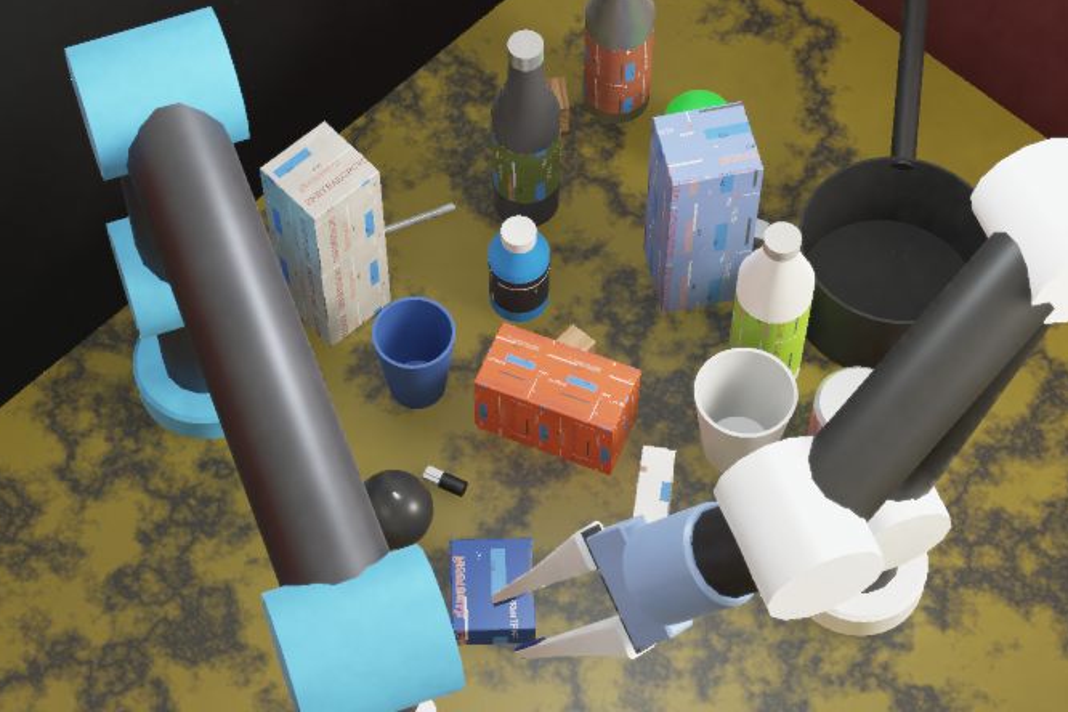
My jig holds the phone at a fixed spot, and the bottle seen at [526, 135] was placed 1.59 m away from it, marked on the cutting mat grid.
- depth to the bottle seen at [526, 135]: 1.59 m.
